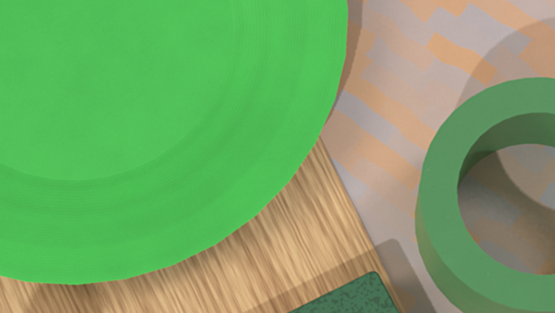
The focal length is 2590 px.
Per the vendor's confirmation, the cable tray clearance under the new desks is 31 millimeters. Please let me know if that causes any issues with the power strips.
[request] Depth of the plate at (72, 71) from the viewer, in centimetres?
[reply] Roughly 122.5 cm
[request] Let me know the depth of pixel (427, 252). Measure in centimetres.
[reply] Roughly 117.7 cm
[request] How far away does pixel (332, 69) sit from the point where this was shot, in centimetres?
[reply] Roughly 120.7 cm
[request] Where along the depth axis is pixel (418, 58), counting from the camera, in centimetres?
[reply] Roughly 123.1 cm
